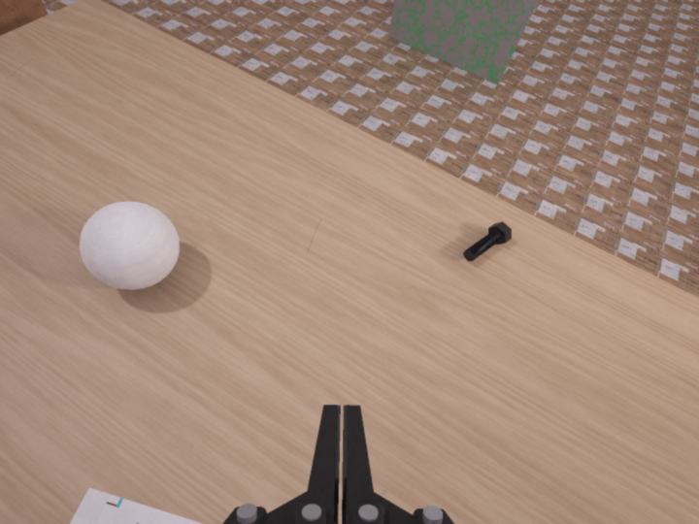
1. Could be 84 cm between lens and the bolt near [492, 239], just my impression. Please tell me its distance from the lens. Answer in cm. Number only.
38
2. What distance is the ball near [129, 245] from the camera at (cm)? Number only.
28.1
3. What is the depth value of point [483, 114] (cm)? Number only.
197.9
